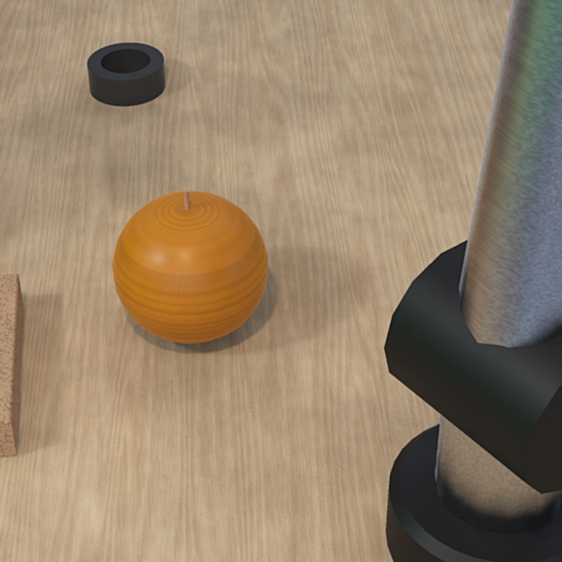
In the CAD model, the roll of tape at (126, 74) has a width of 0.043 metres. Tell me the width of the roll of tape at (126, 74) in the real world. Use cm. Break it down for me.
Physical size ≈ 4.3 cm (your figure)
There's nothing to calculate: the width is 4.3 cm.
